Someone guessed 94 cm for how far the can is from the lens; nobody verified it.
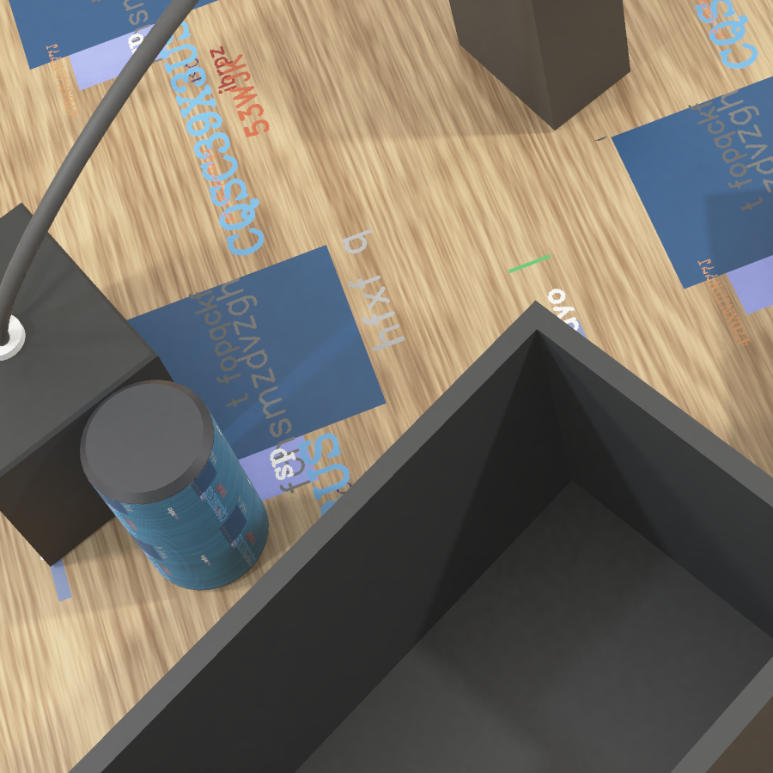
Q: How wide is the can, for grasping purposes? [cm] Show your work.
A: Depth ≈ 95.6 cm
Edges: (118, 519), (233, 452)
Span in pixels = √((233 - 118)² + (519 - 452)²) = 133 px
Focal length ≈ 1960 px
Actual span = depth · span in pixels / focal length = 95.6 · 133 / 1960 = 6.5 cm
